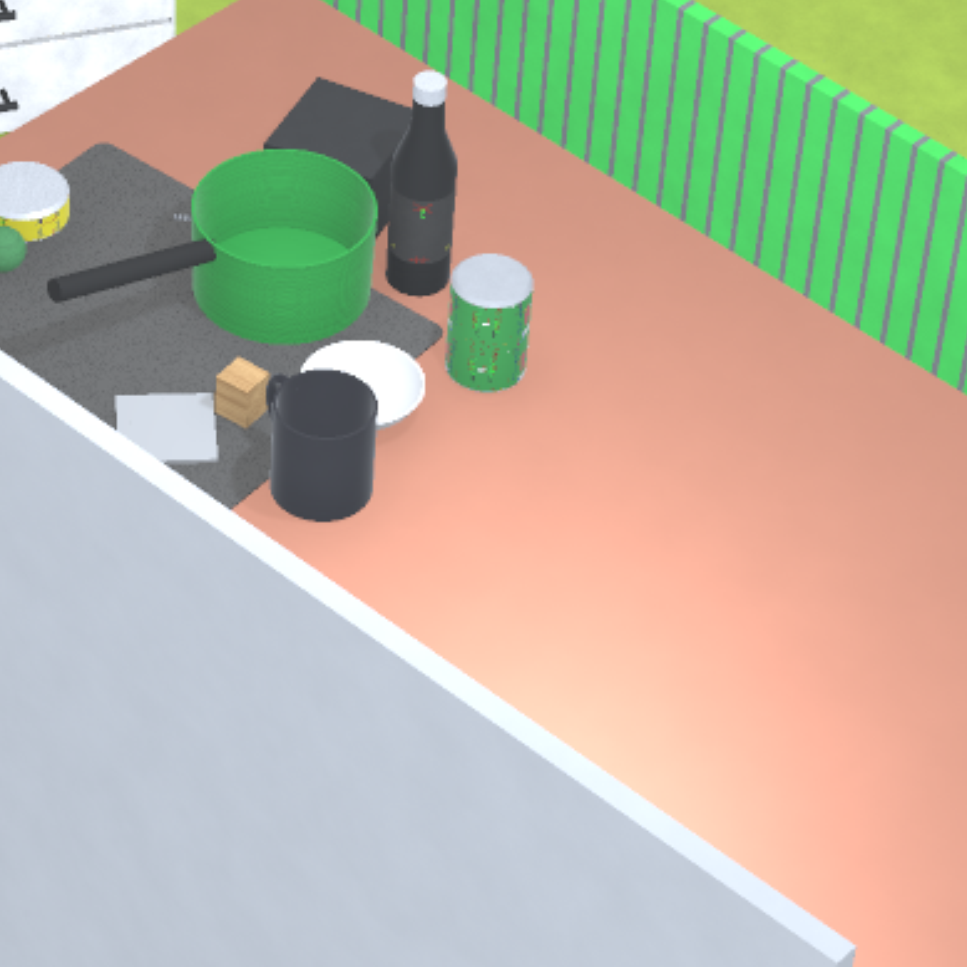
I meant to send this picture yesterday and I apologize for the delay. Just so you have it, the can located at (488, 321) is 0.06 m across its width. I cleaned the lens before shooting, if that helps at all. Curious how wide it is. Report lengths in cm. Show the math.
Actual span = 6.0 cm, as given
No estimate is needed, so the answer is 6.0 cm.
